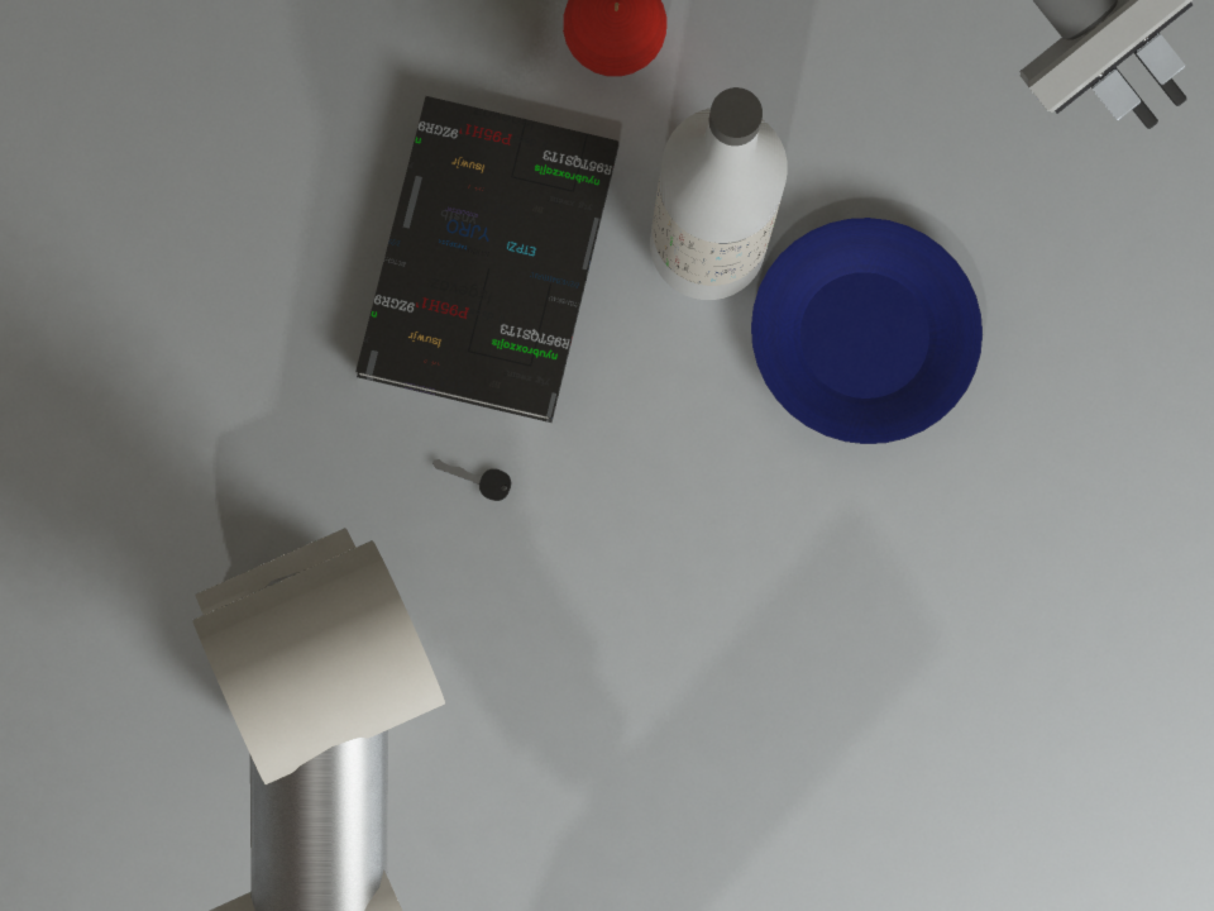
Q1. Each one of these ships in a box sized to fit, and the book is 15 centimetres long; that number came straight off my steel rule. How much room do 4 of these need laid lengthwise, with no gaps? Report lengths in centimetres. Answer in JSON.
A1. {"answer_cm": 60}

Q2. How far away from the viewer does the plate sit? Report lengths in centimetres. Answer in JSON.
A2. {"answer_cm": 180}

